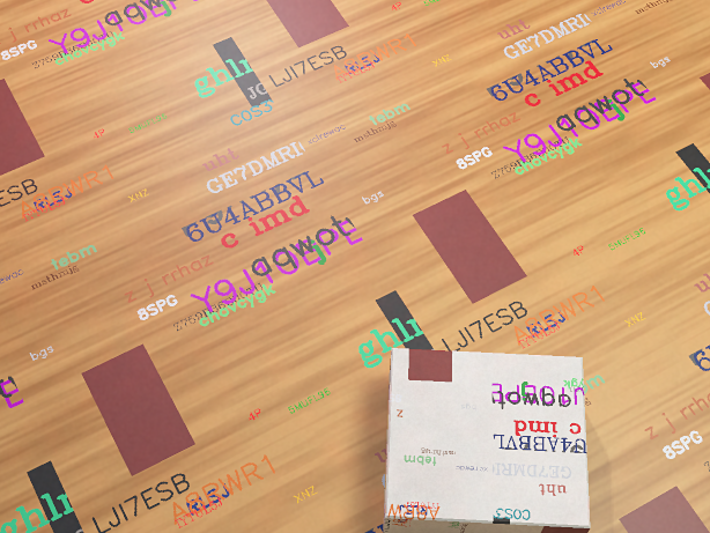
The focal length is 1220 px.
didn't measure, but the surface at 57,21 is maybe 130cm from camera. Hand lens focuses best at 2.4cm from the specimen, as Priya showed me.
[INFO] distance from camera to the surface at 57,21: 63.3cm
